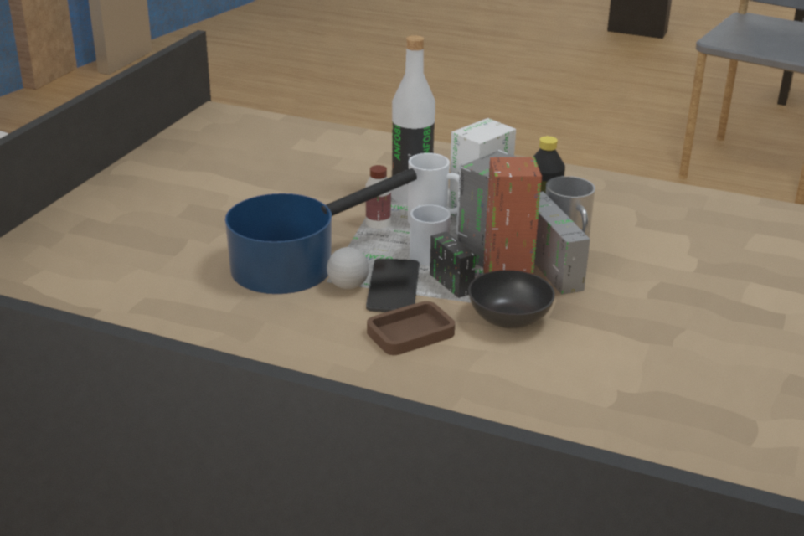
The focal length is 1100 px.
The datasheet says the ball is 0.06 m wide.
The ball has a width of 0.06 m.
